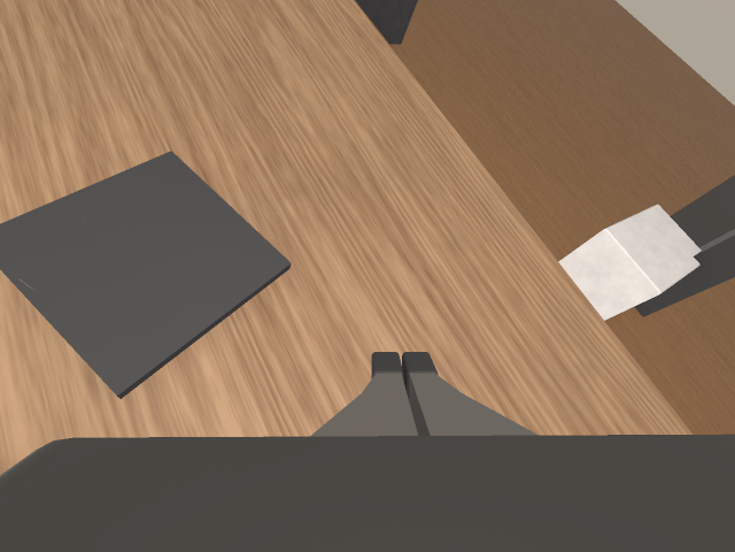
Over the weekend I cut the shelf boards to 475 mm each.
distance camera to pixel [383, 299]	232 mm
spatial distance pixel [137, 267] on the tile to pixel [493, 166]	1688 mm
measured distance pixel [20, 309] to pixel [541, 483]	217 mm
